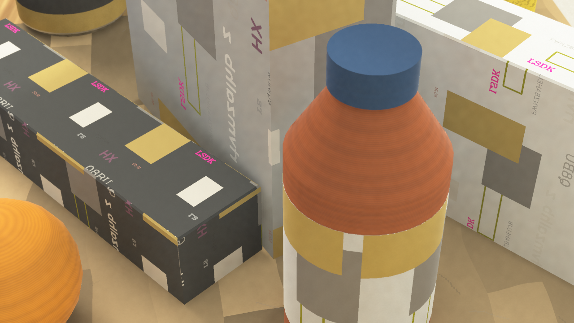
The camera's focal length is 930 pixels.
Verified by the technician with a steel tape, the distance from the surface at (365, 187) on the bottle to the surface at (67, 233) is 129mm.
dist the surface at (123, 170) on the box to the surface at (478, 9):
164mm
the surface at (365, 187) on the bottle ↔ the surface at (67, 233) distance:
129mm
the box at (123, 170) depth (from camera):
394mm
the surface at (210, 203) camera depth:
377mm
